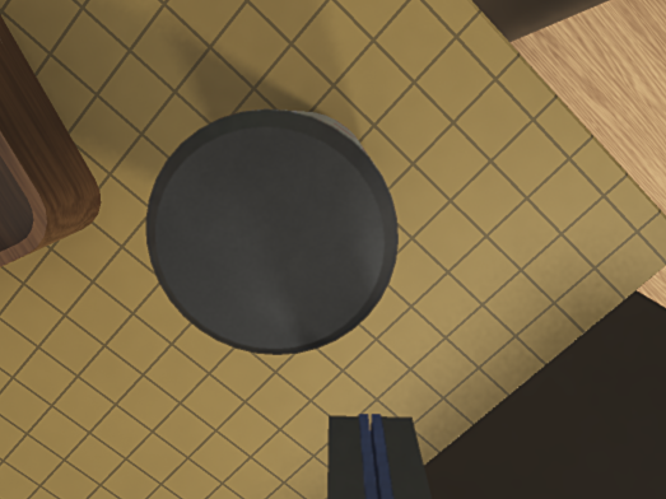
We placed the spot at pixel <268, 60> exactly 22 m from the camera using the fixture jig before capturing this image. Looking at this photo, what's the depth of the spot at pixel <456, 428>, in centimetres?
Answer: The depth is 27.5 cm.
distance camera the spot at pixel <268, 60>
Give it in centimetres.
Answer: Roughly 22.1 cm. The 22 m figure must have the wrong number or unit.
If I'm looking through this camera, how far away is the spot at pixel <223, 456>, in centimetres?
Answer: Close to 28.3 cm.
